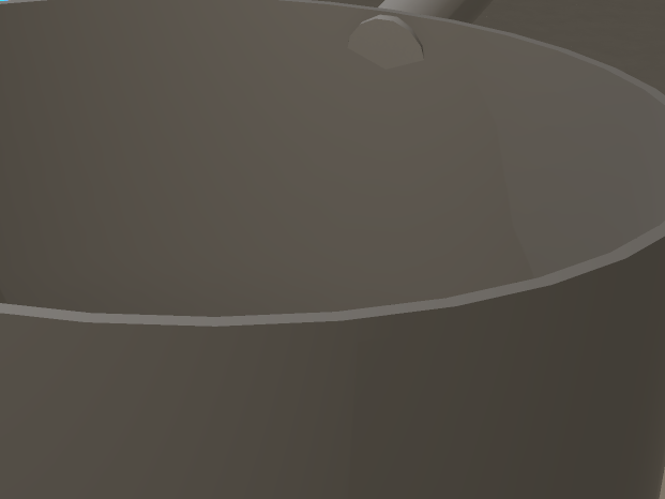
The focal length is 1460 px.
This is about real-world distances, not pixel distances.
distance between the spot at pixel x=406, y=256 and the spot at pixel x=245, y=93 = 6.1 cm.
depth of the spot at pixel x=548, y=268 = 35.8 cm.
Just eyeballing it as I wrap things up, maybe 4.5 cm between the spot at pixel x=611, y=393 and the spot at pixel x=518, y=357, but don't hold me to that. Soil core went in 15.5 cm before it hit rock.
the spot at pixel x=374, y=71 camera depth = 37.9 cm.
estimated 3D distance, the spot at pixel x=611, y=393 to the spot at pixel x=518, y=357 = 2.8 cm.
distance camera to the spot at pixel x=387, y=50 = 37.4 cm.
